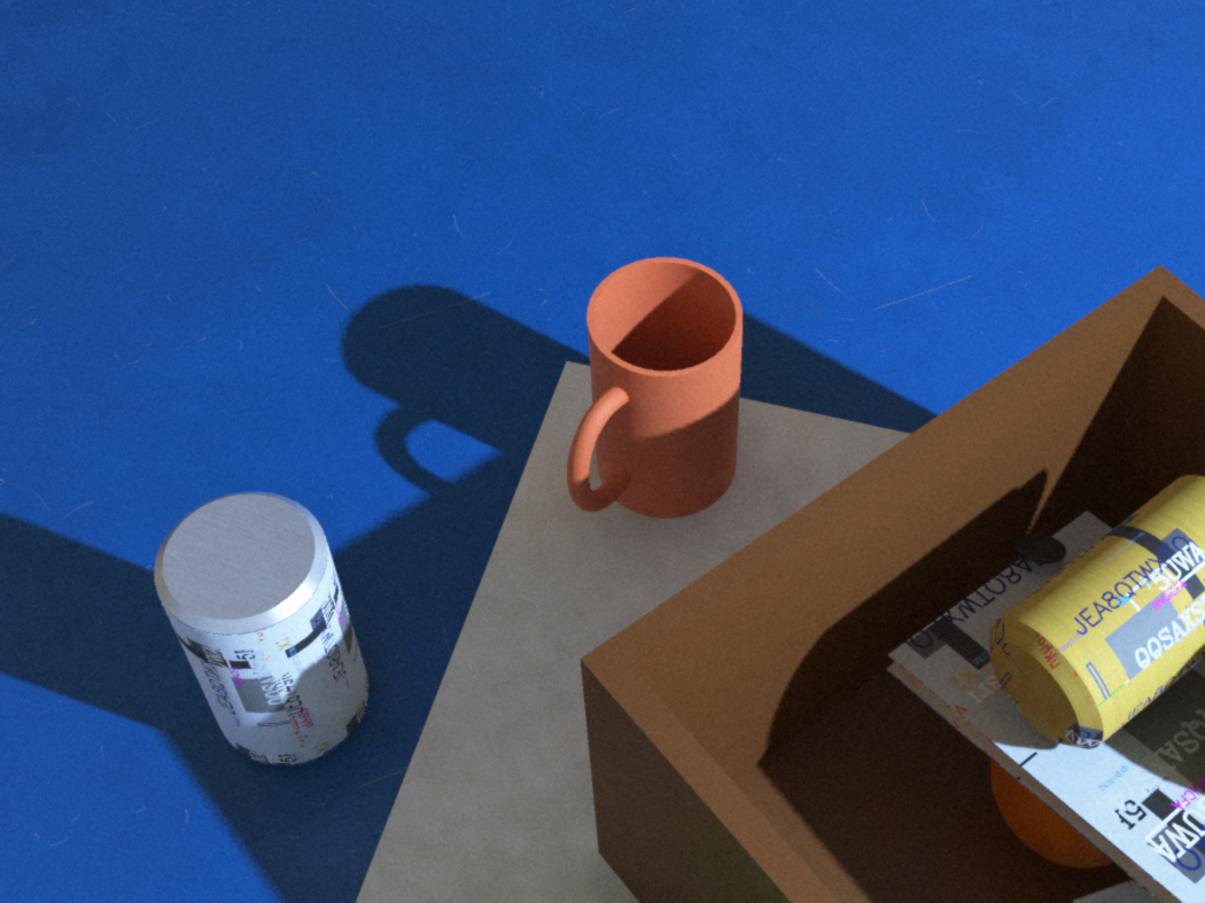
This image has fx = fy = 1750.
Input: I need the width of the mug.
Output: In reality, the mug is 67 millimeters wide.
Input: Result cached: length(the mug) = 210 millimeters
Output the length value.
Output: The longest visible dimension of the mug is 210 millimeters.
